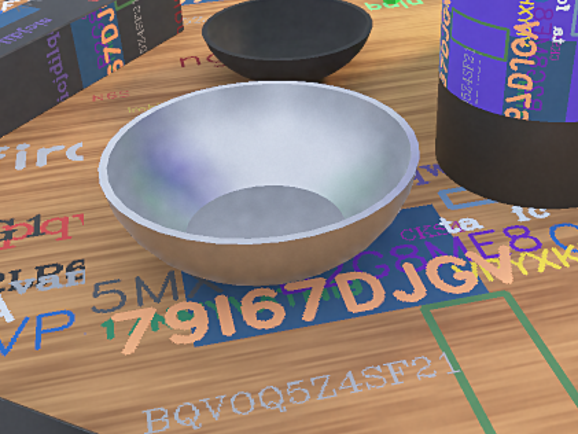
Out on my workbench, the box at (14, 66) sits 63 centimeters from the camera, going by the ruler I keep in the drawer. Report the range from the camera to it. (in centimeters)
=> 63 centimeters
